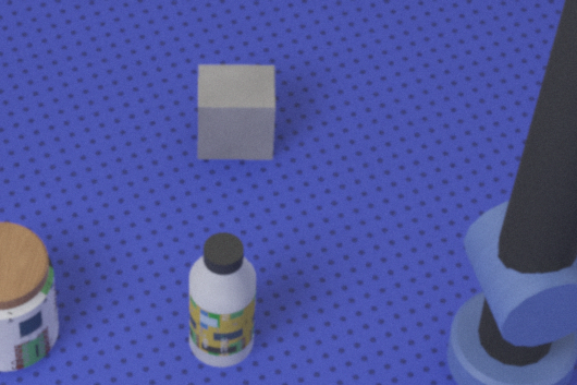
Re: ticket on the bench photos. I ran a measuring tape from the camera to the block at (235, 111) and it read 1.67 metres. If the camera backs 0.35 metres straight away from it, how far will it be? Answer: 2.02 metres
